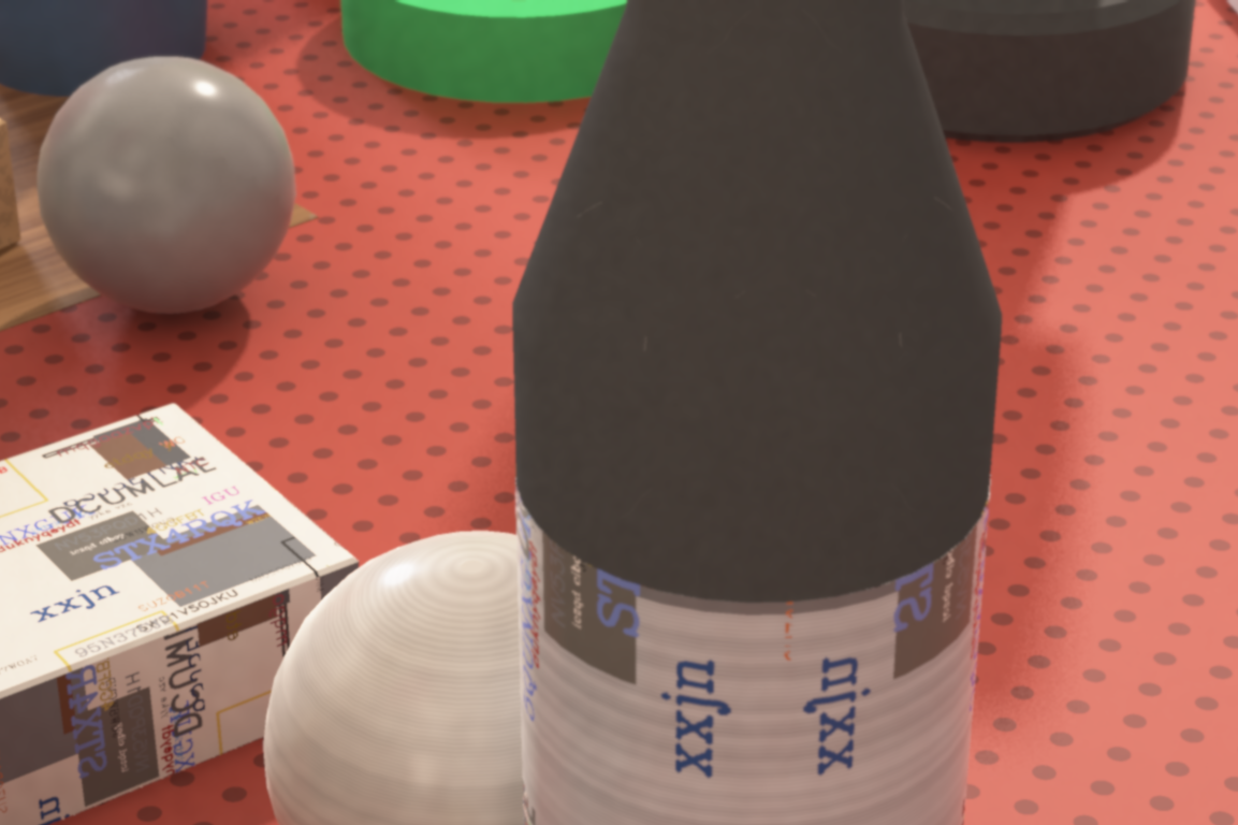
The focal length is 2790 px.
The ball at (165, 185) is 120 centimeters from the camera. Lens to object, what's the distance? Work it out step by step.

Distance = 120.0 cm (as stated)
So the depth is 120.0 cm.
